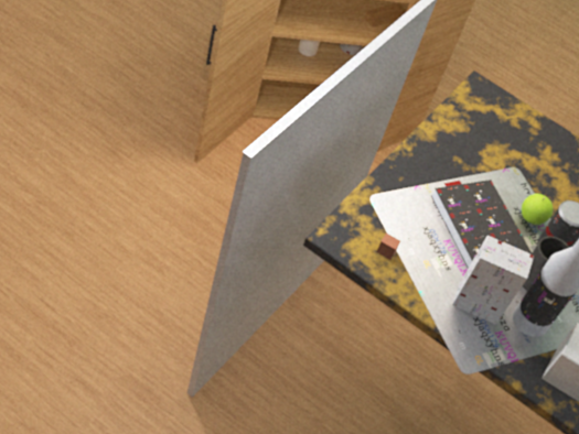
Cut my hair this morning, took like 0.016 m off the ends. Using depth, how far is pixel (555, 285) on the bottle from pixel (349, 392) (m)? 1.12 m
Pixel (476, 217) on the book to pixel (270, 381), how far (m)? 0.97 m
